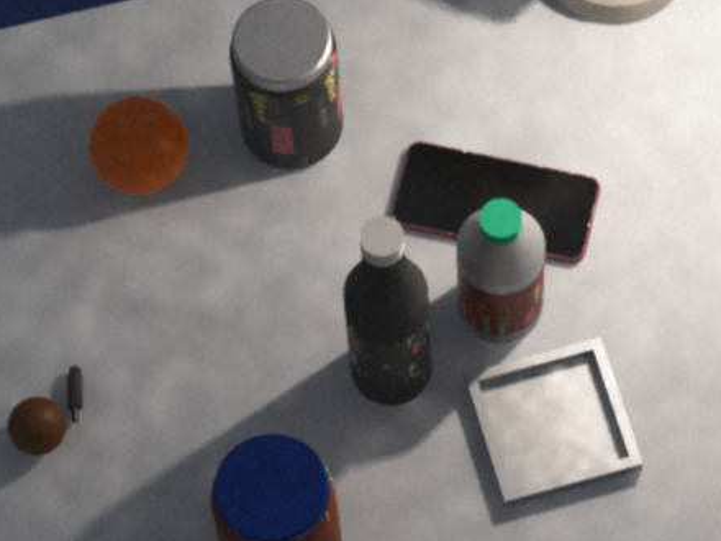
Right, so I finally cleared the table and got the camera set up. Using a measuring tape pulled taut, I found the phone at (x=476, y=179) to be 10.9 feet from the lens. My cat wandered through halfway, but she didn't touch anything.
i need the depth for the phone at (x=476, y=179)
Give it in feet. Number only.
10.9

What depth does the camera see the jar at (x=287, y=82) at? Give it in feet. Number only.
10.4

